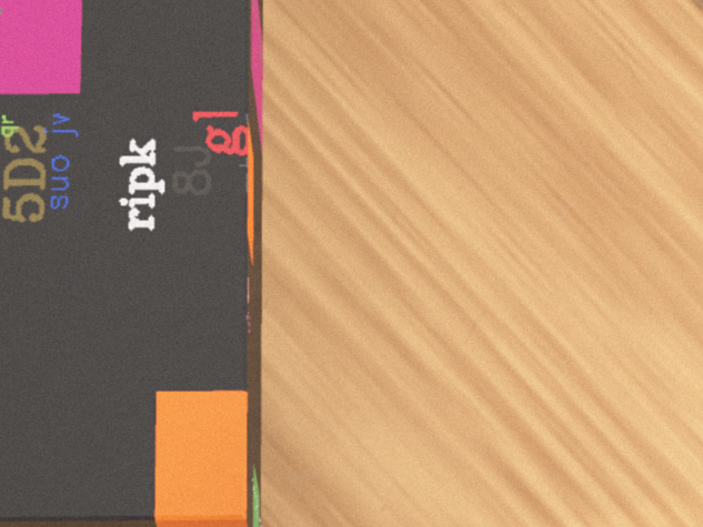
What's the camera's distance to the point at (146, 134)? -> 834 mm
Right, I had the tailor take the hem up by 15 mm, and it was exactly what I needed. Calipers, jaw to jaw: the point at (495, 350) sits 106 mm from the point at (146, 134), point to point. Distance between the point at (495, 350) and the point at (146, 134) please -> 106 mm
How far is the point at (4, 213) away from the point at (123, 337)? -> 37 mm
